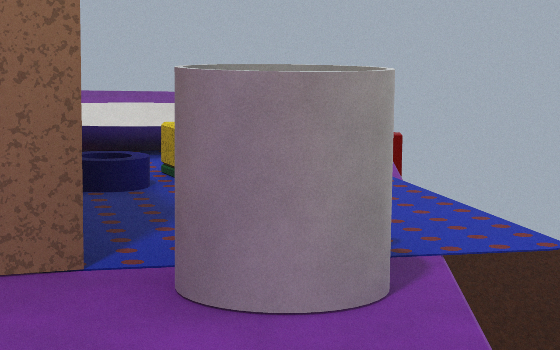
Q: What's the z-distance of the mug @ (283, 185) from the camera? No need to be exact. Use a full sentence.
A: The distance from the camera to the mug @ (283, 185) is 14 inches.
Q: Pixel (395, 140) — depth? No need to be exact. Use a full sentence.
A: Relative to the camera, pixel (395, 140) sits at a depth of 147 inches.
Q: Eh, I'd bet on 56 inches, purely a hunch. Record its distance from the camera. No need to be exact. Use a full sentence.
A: The z-distance from the camera to pixel (395, 140) is 147 inches.
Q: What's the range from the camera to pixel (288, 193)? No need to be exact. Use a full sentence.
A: The distance from the camera to pixel (288, 193) is 14 inches.
